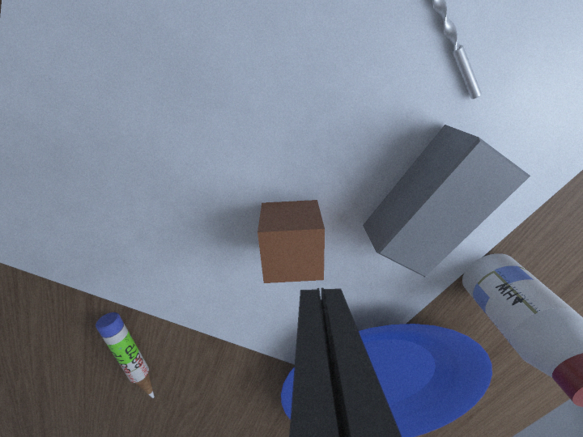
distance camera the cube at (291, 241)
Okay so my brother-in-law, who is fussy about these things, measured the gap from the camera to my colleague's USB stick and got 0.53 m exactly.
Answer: 0.159 m.
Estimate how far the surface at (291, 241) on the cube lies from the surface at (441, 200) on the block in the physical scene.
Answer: 0.086 m.
